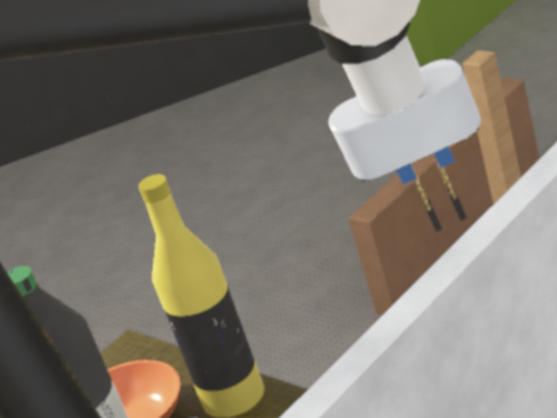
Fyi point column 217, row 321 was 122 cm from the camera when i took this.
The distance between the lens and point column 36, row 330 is 94 cm.
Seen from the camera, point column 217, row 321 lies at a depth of 122 cm.
